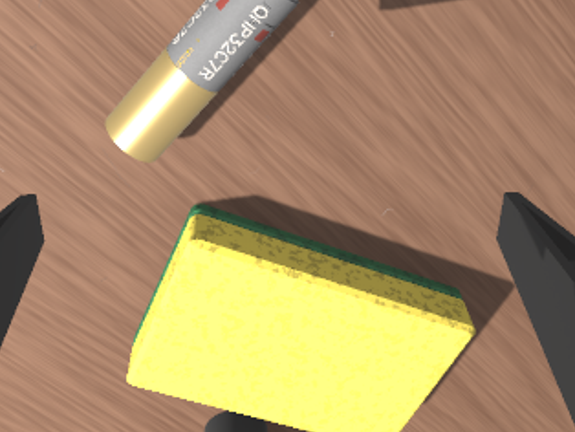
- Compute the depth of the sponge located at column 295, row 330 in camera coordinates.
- The sponge located at column 295, row 330 has a depth from the camera of 10.3 inches.
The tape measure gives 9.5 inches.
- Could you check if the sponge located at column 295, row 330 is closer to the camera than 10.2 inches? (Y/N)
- Y.
